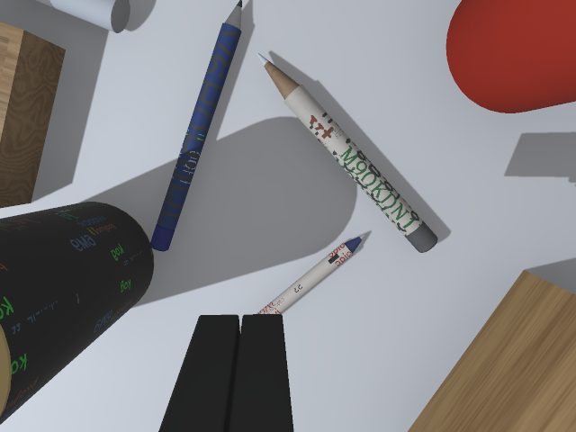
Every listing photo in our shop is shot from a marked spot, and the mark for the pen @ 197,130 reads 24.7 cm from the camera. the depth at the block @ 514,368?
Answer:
Depth: 22.7 cm.
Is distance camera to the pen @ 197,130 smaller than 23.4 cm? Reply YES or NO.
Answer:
NO
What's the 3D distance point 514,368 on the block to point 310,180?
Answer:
16.2 cm
